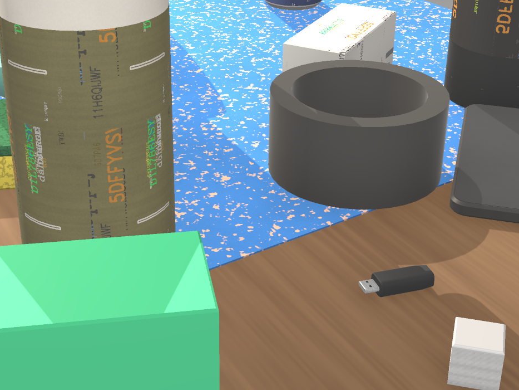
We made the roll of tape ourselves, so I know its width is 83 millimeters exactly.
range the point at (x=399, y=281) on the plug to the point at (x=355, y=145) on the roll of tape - 74 millimeters.
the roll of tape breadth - 83 millimeters.
